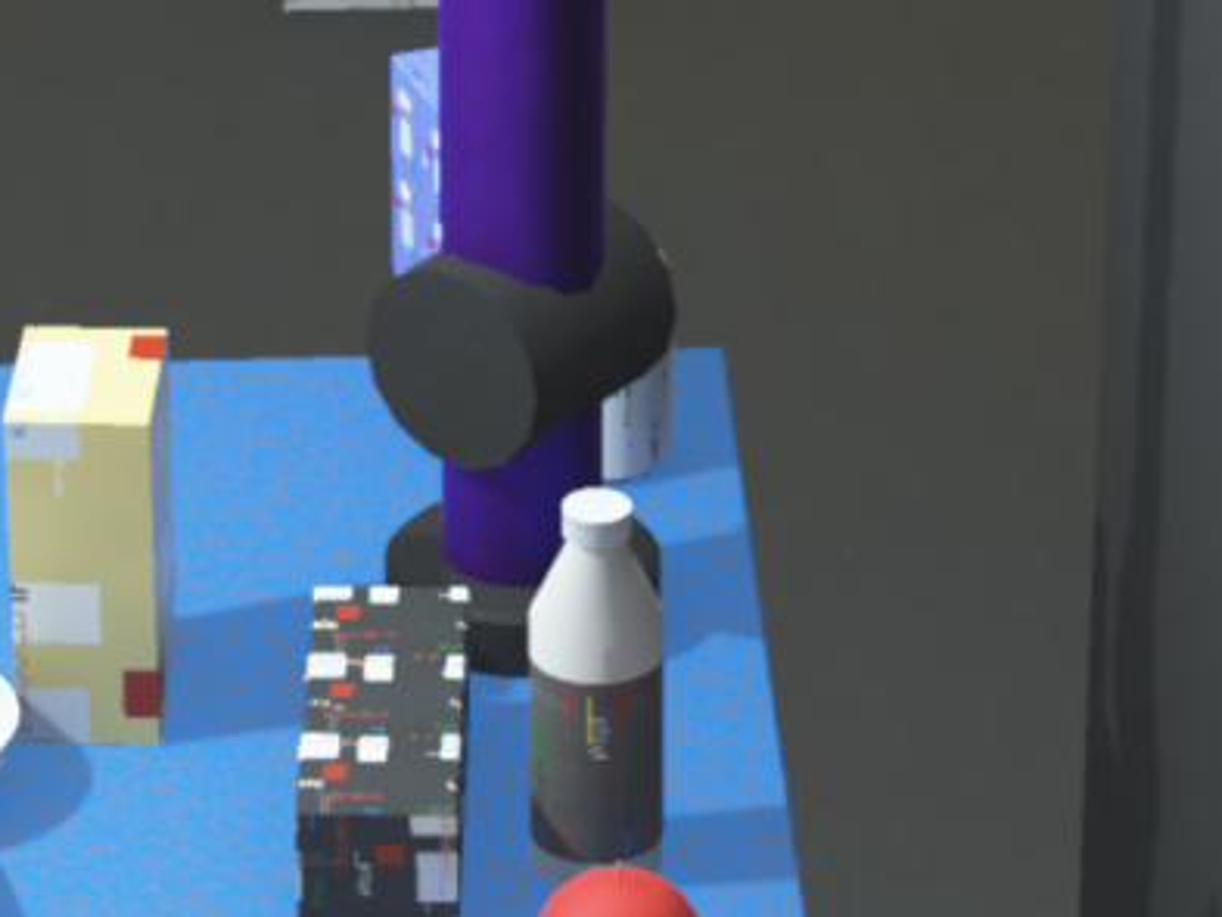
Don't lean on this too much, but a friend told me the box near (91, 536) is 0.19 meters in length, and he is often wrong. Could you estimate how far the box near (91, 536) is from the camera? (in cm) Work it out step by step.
True size ≈ 19.0 cm
Edge pixels: (84, 332), (97, 742)
Size in pixels = √((97 − 84)² + (742 − 332)²) = 410 px
Focal length ≈ 7190 px
Depth = focal length × true size ÷ size in pixels = 7190 × 19.0 ÷ 410 = 333.2 cm
